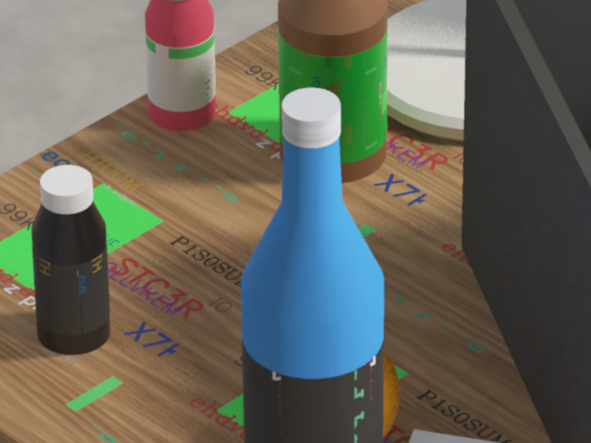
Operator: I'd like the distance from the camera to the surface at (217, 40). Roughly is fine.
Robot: Relative to the camera, the surface at (217, 40) sits at a depth of 4.1 m.
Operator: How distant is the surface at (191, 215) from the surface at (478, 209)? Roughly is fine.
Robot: As the crow flies, the surface at (478, 209) to the surface at (191, 215) is 0.2 m.
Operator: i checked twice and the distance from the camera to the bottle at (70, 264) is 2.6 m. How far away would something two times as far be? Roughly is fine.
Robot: That would be 5.2 m.
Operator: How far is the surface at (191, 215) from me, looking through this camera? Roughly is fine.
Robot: The surface at (191, 215) has a depth from the camera of 2.8 m.
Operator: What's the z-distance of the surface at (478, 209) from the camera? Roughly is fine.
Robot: Seen from the camera, the surface at (478, 209) lies at a depth of 2.7 m.
